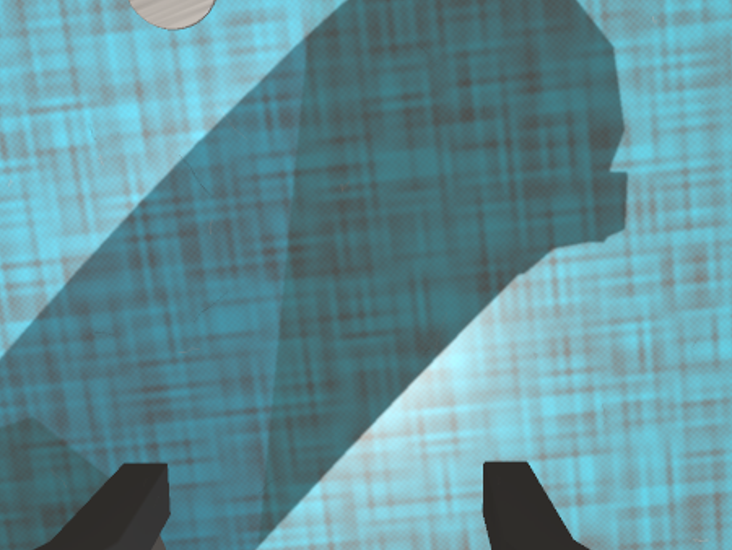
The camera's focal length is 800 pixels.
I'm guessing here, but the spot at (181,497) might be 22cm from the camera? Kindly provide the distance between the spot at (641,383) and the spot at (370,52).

Around 12.3cm.

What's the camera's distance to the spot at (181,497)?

24.4cm or so.

